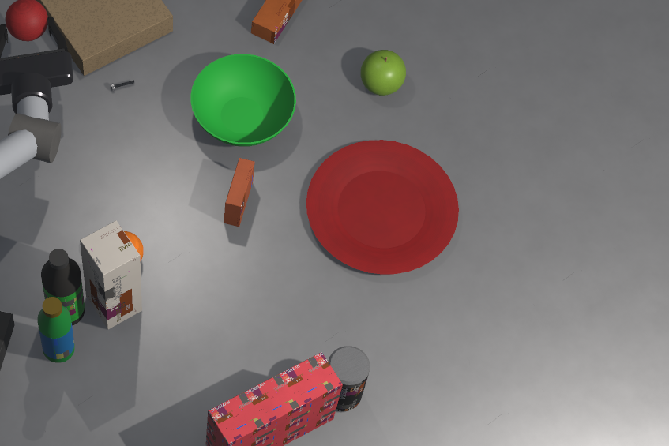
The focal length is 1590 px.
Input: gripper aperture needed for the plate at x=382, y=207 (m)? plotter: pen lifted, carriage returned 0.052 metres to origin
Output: Somewhere near 0.26 metres.
